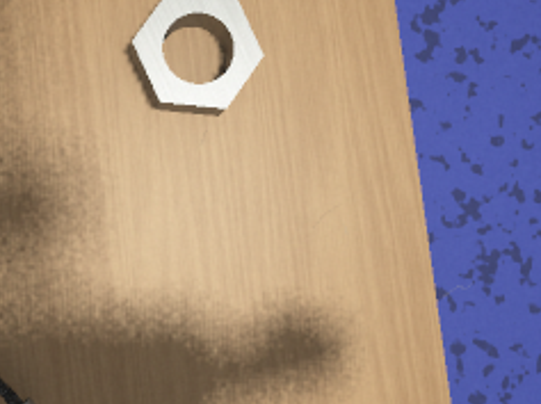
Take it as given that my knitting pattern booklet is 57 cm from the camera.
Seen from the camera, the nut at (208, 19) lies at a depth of 27 cm.
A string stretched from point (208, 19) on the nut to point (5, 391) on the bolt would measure 14 cm.
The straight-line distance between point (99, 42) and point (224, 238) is 8 cm.
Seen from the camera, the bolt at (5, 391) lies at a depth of 26 cm.
